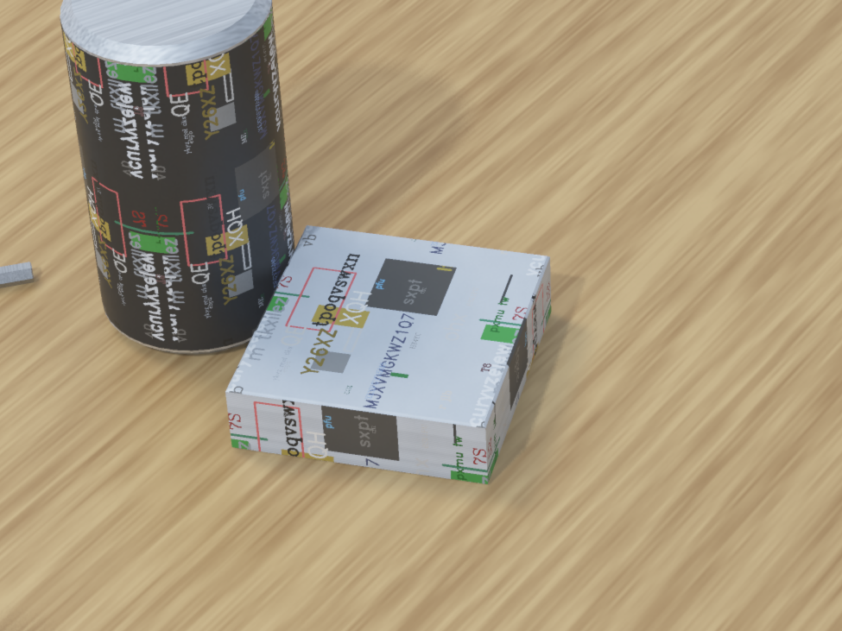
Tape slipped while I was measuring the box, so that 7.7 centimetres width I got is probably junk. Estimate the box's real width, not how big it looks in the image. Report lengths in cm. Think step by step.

Depth ≈ 93.0 cm
Edge pixels: (255, 332), (528, 371)
Apparent span = √((528 − 255)² + (371 − 332)²) = 276 px
Focal length ≈ 2900 px
Actual span = depth × apparent span / focal length = 93.0 × 276 / 2900 = 8.9 cm
